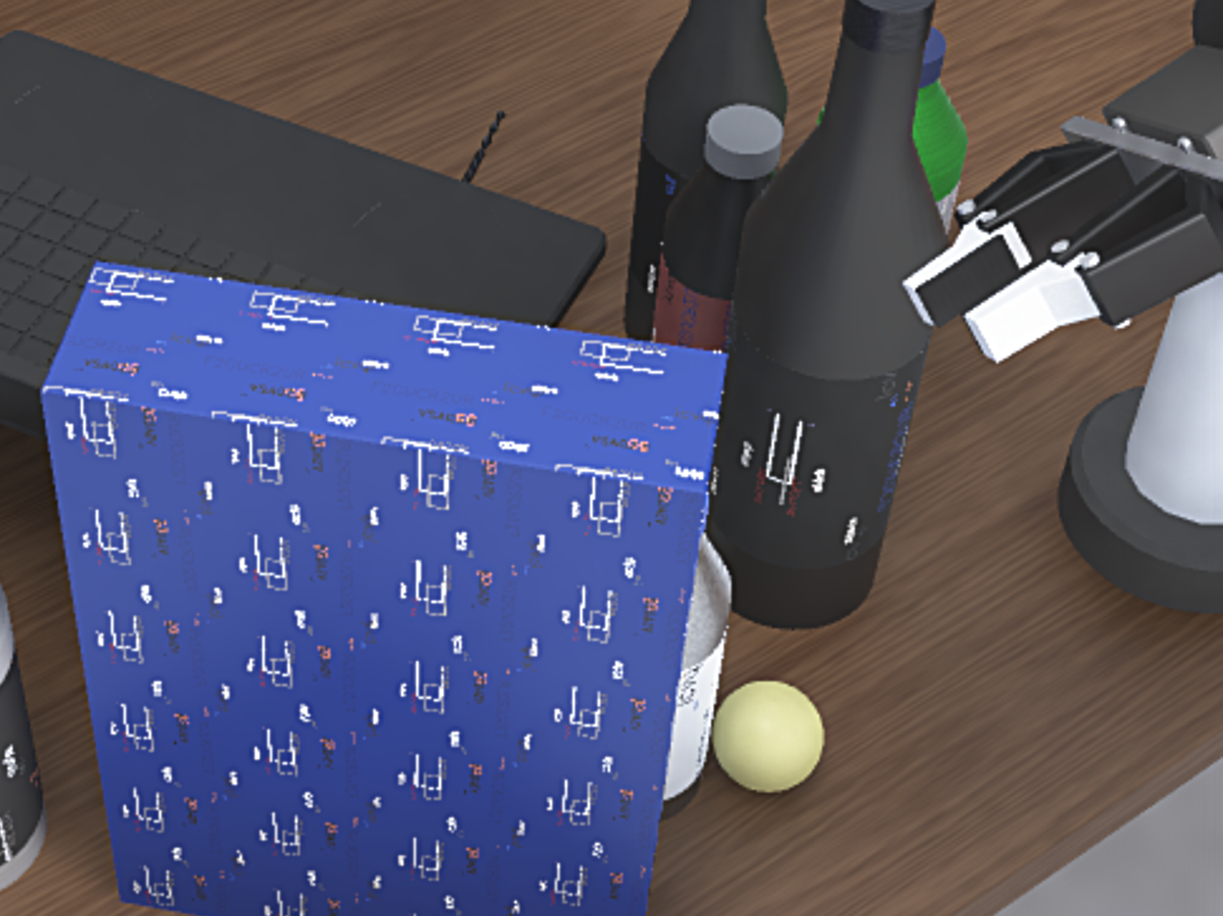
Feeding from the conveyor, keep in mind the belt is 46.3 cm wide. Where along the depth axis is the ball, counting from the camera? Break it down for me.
Real span ≈ 4.0 cm
Edge pixels: (718, 752), (818, 719)
Span in pixels = √((818 - 718)² + (752 - 719)²) = 105 px
Focal length ≈ 2420 px
Distance = focal length × real span / span in pixels = 2420 × 4.0 / 105 = 92.2 cm
